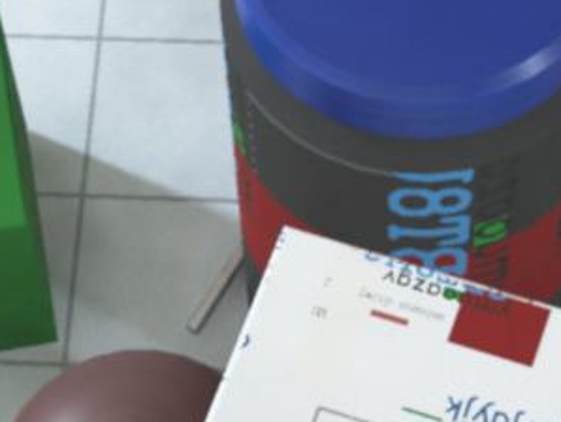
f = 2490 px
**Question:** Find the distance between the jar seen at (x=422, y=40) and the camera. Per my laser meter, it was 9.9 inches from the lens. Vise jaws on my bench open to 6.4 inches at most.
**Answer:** 9.9 inches.

